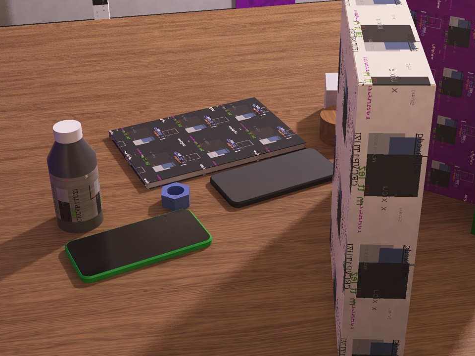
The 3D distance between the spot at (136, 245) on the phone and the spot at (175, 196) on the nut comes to 9.1cm.
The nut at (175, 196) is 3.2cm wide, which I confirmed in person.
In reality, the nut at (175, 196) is 3.2cm wide.
